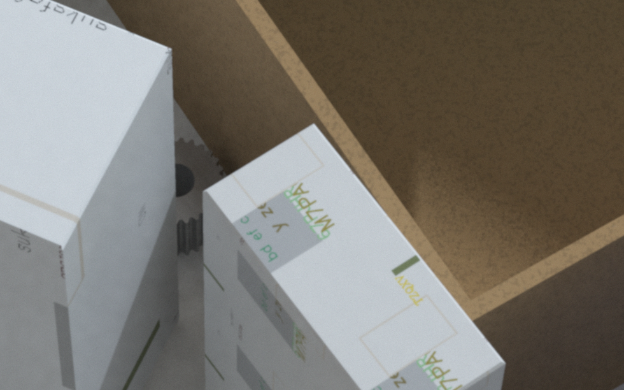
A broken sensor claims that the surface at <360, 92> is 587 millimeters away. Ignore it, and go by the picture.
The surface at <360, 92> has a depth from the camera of 1137 millimeters.
